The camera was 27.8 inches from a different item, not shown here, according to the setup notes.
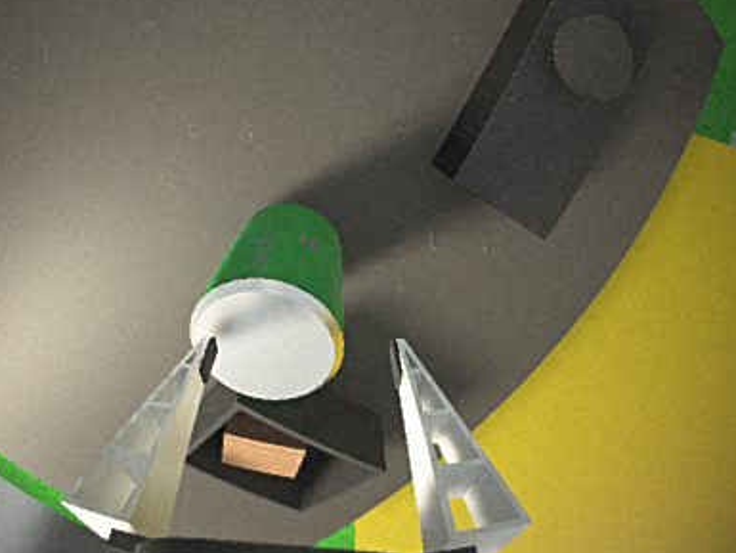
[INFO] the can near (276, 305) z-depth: 5.7 inches
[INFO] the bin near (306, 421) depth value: 10.6 inches
